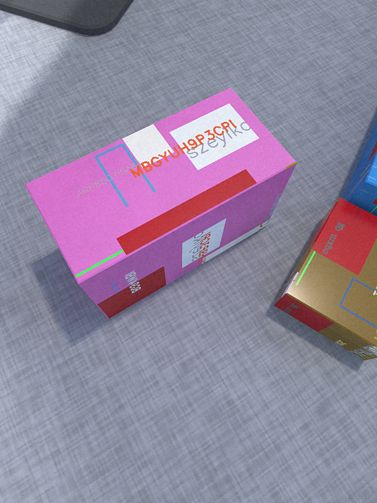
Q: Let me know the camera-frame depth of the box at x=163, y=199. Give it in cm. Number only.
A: 19.1
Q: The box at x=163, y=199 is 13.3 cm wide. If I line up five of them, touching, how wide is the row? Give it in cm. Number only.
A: 66.5
